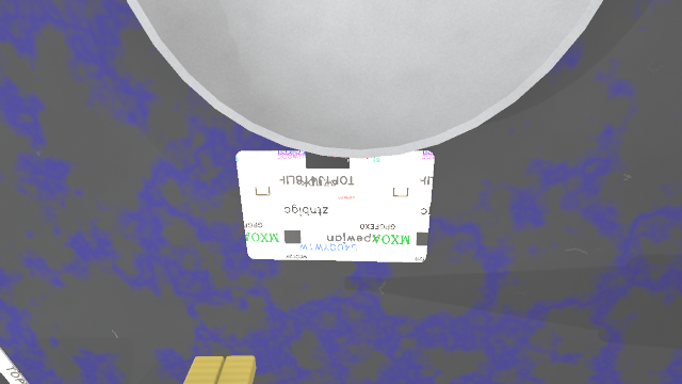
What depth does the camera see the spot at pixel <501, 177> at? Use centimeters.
~14.4 centimetres
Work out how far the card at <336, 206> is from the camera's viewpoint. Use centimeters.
~15.2 centimetres
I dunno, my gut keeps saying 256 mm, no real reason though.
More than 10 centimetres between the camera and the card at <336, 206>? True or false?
true
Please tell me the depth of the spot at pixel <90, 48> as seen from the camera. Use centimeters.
~13.6 centimetres
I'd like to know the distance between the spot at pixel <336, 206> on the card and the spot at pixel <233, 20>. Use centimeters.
~8.3 centimetres
